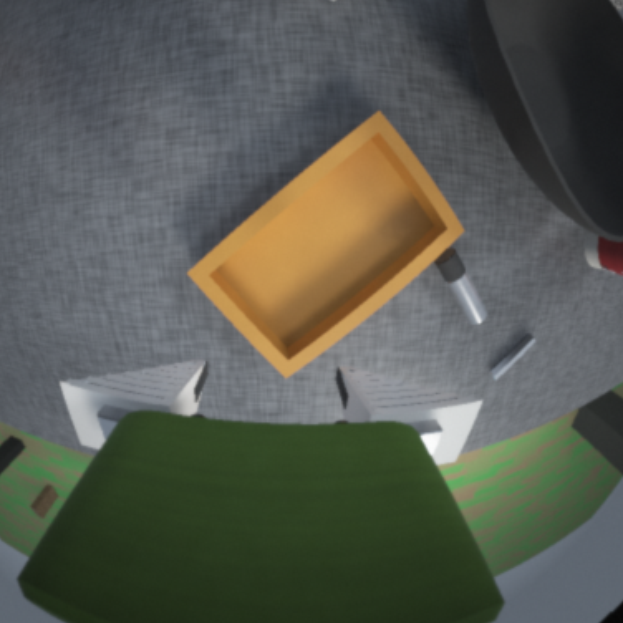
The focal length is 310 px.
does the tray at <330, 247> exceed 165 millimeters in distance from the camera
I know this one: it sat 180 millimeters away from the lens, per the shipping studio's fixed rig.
Yes.
